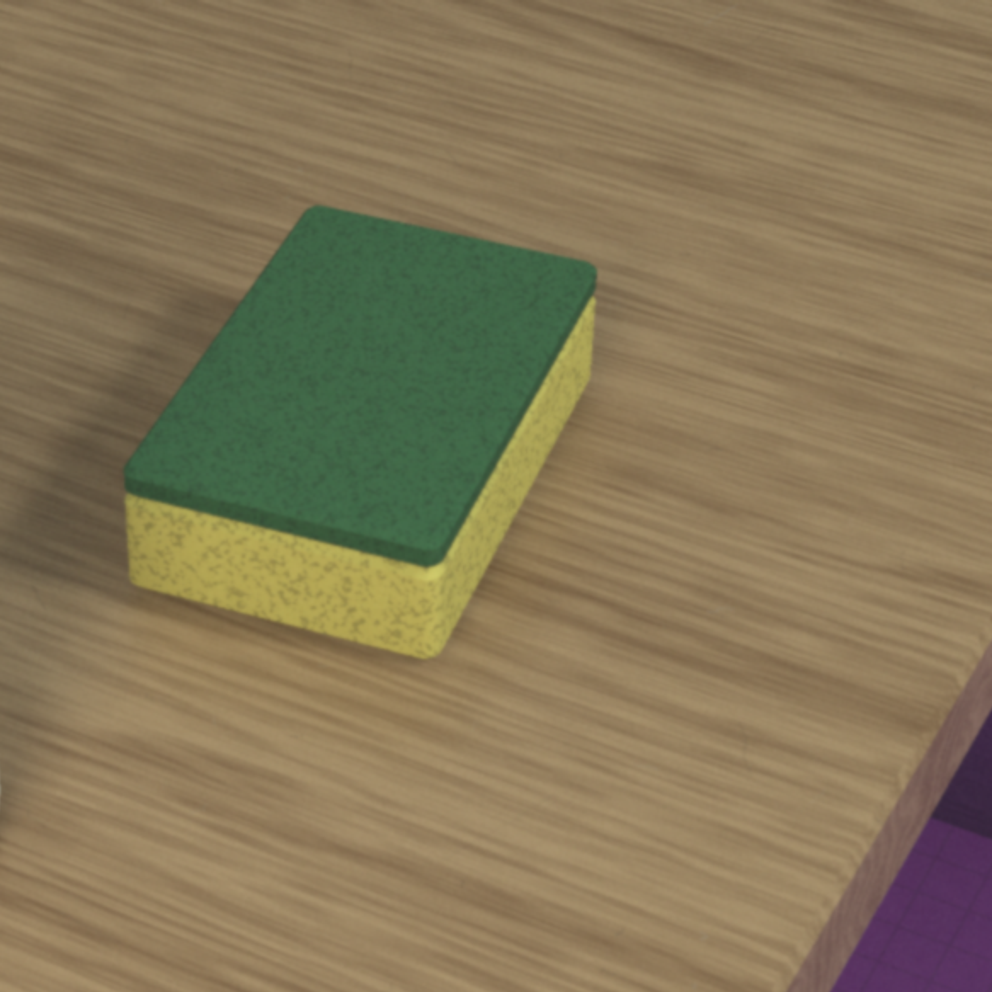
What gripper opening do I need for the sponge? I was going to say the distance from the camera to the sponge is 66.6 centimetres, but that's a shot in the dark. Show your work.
Depth ≈ 57.4 cm
Edge pixels: (185, 378), (540, 469)
Span in the image = √((540 - 185)² + (469 - 378)²) = 366 px
Focal length ≈ 3040 px
True span = depth · span in the image / focal length = 57.4 · 366 / 3040 = 6.9 cm
